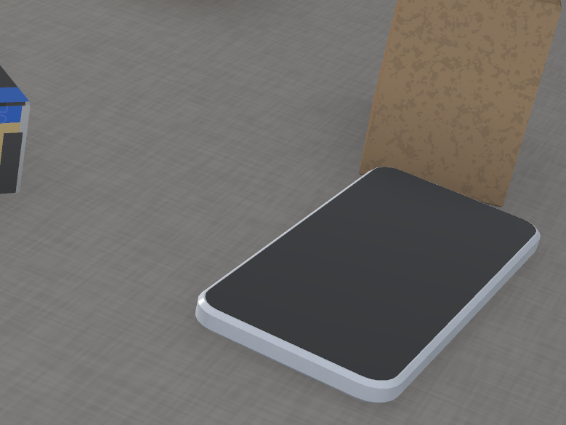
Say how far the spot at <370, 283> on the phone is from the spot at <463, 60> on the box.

Approximately 111 mm

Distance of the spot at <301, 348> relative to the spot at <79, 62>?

Approximately 227 mm

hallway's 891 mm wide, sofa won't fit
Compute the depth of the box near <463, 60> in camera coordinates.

Approximately 560 mm

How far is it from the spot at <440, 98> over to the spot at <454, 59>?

Approximately 16 mm

